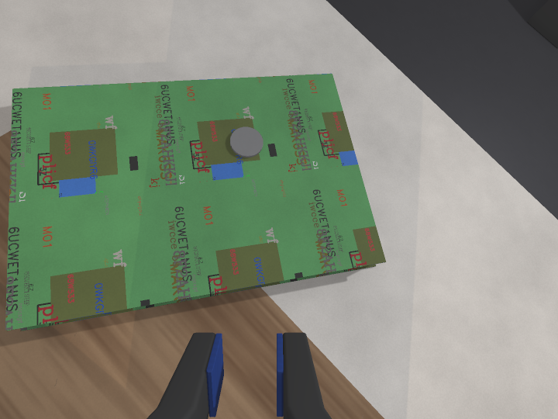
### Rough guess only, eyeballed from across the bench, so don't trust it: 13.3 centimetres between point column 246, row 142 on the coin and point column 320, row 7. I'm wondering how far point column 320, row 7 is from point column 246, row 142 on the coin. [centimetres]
14.8

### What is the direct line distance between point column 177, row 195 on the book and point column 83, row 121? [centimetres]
6.9

